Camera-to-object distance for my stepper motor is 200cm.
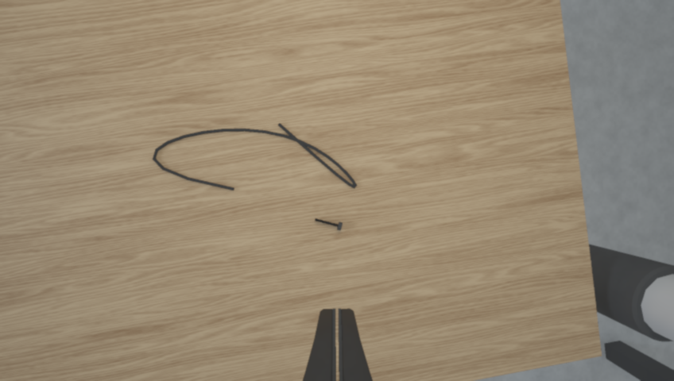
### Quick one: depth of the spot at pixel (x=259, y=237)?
37cm

